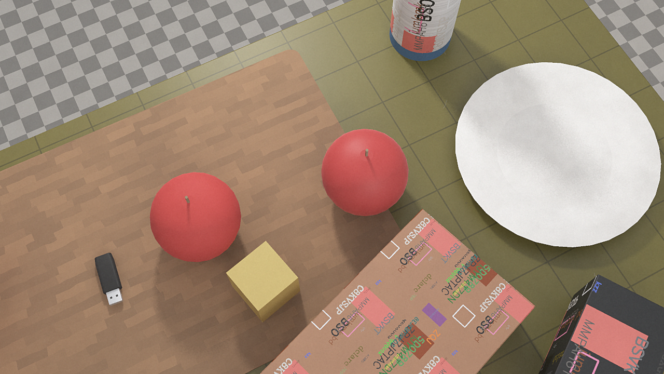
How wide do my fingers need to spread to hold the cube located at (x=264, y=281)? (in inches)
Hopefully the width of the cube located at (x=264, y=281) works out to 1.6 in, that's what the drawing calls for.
The cube located at (x=264, y=281) measures 1.8 in across.
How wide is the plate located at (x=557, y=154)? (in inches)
The true width of the plate located at (x=557, y=154) is 7.7 in.
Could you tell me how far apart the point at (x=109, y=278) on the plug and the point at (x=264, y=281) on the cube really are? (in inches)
Going straight from the point at (x=109, y=278) on the plug to the point at (x=264, y=281) on the cube covers 5.8 in.
